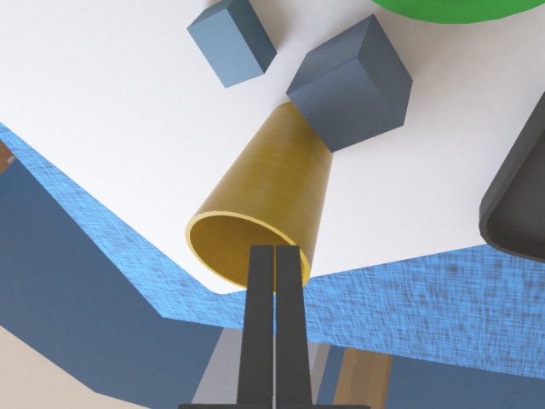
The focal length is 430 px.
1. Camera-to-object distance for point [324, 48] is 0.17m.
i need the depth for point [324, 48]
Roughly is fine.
0.17m
